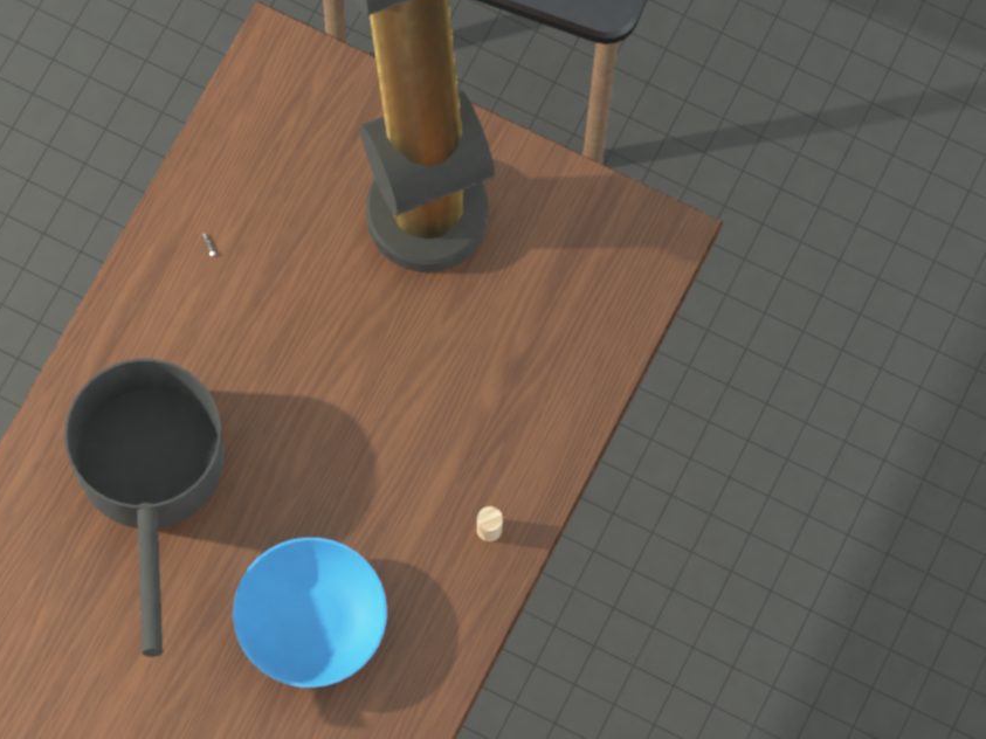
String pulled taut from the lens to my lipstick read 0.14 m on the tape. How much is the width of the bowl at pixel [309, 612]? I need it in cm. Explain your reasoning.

Distance from the camera ≈ 349.5 cm
Endpoints: (233, 612), (385, 612)
Span in the image = 385 - 233 = 152 px
Focal length ≈ 3220 px
Actual span = distance from the camera * span in the image / focal length = 349.5 * 152 / 3220 = 16.5 cm
